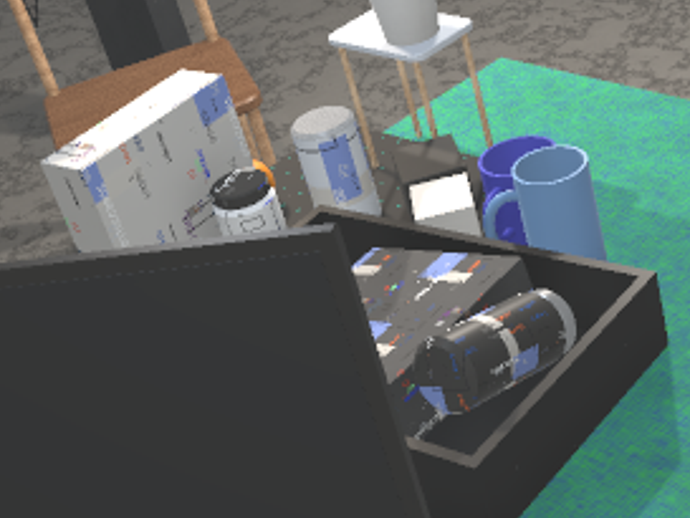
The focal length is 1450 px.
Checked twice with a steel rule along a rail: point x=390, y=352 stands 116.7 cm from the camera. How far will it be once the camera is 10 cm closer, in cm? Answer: It works out to 106.7 cm.
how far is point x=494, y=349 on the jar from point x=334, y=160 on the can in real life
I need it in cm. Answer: Straight line: 41.2 cm.
